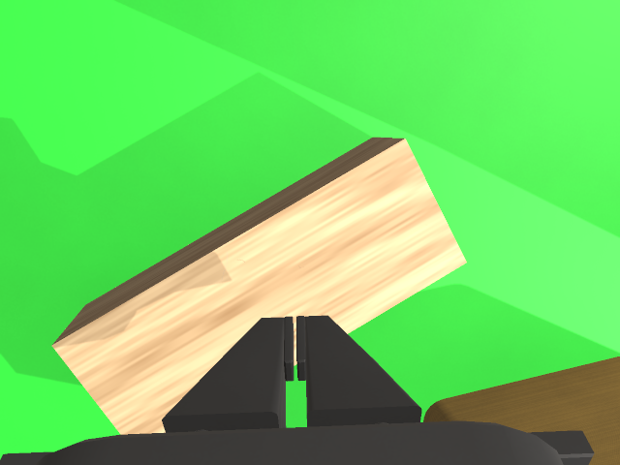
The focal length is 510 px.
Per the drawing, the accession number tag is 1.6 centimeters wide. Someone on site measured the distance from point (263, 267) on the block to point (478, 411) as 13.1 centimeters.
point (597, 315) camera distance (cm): 25.4
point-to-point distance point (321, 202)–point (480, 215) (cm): 9.3
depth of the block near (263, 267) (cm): 18
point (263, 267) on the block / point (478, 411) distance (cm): 13.1
